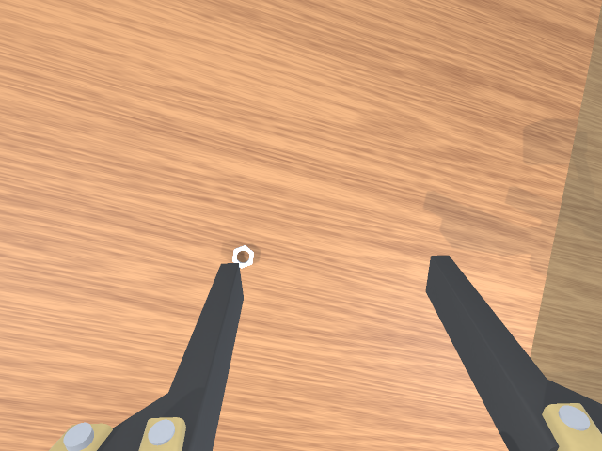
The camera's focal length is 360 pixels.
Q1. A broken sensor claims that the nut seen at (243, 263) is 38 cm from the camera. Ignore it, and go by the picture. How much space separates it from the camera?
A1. Approx. 34.7 cm

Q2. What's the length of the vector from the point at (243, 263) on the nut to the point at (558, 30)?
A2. Approx. 44.6 cm

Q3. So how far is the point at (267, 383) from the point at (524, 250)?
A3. Approx. 31.9 cm

